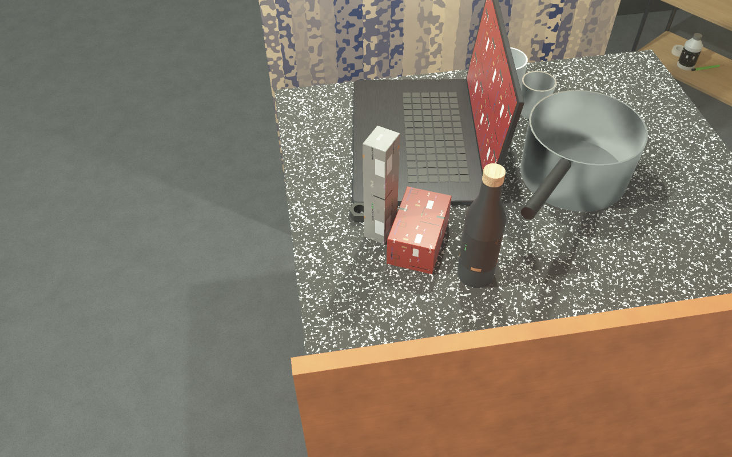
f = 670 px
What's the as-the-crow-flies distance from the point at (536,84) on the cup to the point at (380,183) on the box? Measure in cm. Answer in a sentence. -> A straight line from the point at (536,84) on the cup to the point at (380,183) on the box would be 49.6 centimetres long.
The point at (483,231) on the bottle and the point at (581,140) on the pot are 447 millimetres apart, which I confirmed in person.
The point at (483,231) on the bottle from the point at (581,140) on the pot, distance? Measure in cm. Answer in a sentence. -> Going straight from the point at (483,231) on the bottle to the point at (581,140) on the pot covers 44.7 centimetres.
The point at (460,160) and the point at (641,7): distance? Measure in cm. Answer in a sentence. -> The point at (460,160) and the point at (641,7) are 208.3 centimetres apart.
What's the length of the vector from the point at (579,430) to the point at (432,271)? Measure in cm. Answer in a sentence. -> The direct distance between the point at (579,430) and the point at (432,271) works out to 33 centimetres.
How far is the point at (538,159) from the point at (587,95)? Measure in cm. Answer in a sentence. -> The Euclidean distance from the point at (538,159) to the point at (587,95) measures 18 centimetres.
